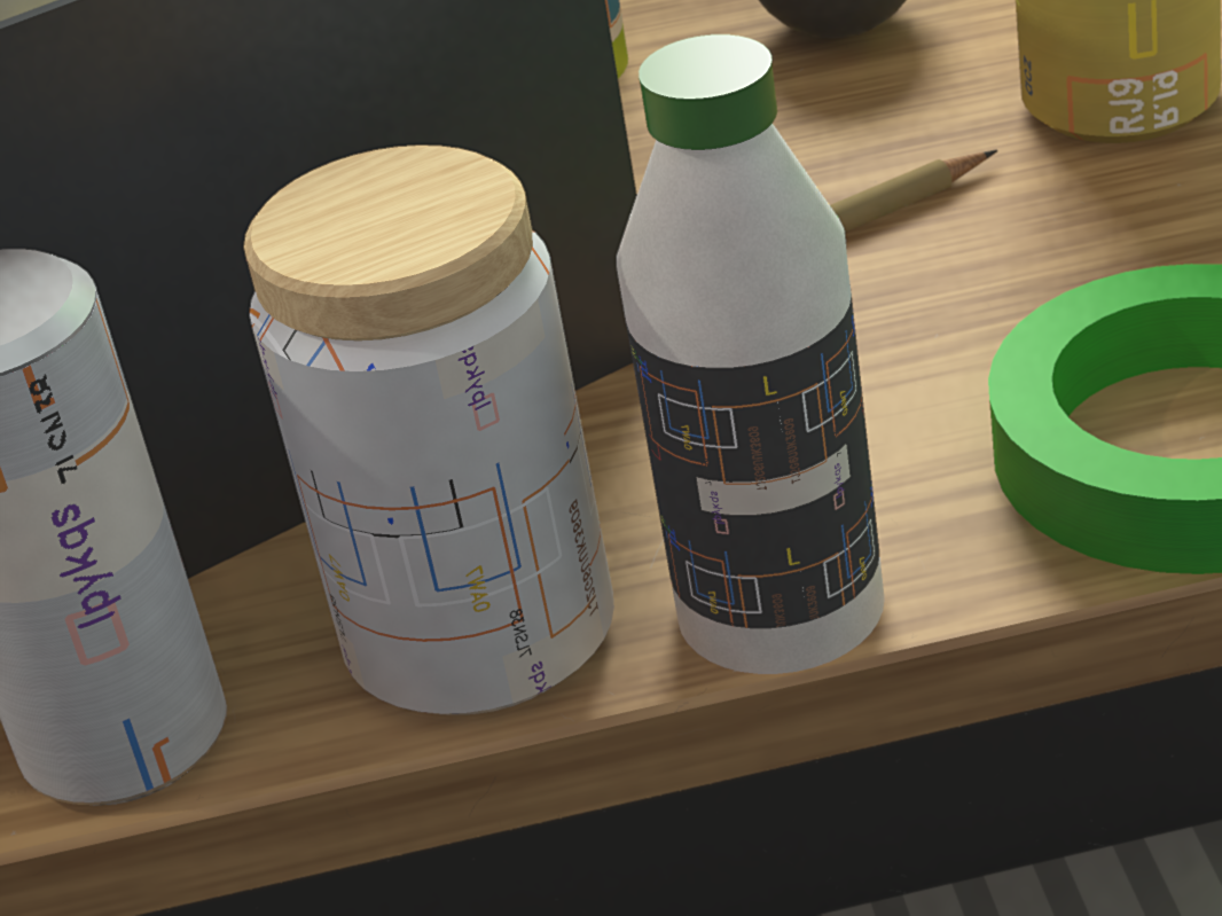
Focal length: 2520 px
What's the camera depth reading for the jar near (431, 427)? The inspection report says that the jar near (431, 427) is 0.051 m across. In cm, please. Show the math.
Real size = 5.1 cm (from the question)
Opposite edges: (292, 466), (574, 395)
Size in pixels = sqrt((574 - 292)^2 + (466 - 395)^2) = 291 px
Depth = focal length * real size / size in pixels = 2520 * 5.1 / 291 = 44.2 cm
